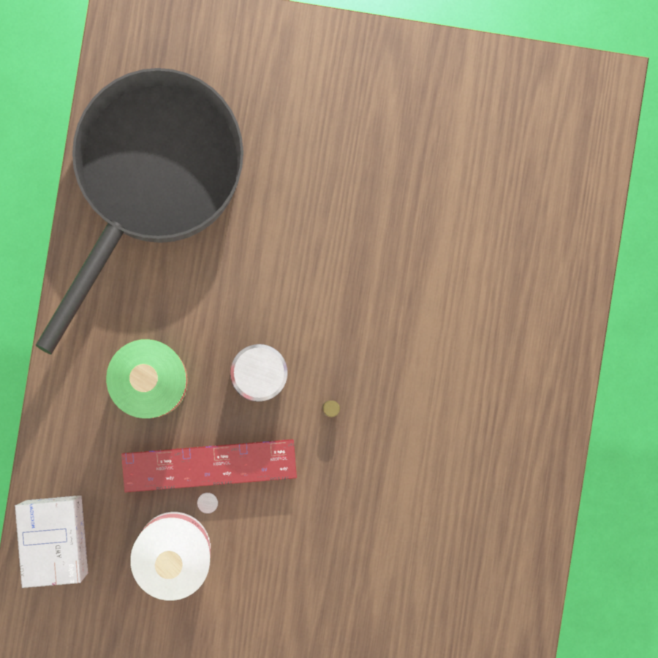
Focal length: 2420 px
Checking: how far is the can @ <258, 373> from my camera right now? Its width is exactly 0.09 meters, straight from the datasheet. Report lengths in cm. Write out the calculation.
Actual size = 9.0 cm (your figure)
Edges: (230, 372), (286, 372)
Apparent size = 286 - 230 = 56 px
Distance = focal length * actual size / apparent size = 2420 * 9.0 / 56 = 388.9 cm
